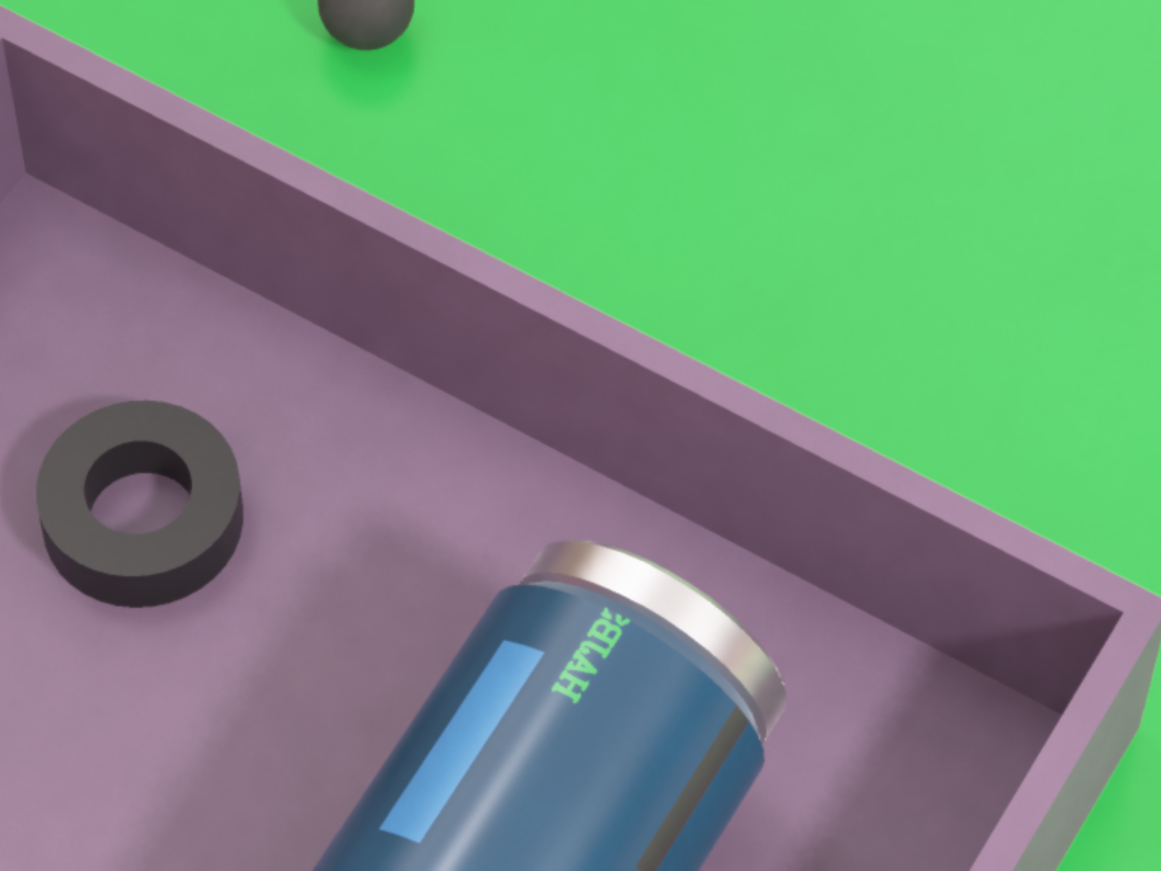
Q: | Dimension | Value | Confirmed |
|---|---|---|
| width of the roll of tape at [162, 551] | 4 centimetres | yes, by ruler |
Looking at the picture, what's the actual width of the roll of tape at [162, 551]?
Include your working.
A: Real size = 4.0 cm (your figure)
So the width is 4.0 cm.
